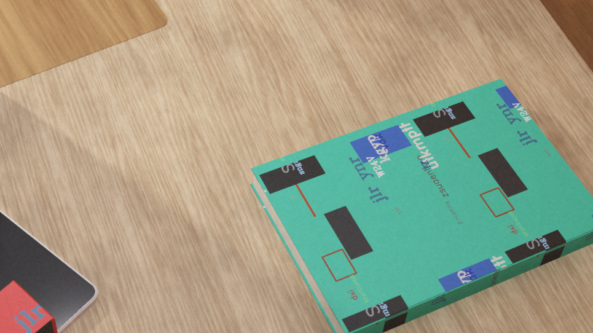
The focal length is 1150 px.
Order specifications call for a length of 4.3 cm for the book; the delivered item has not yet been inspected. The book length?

About 25 cm

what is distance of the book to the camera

About 94.3 cm

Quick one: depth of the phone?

About 91.2 cm

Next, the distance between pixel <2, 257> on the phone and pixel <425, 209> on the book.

About 34.2 cm

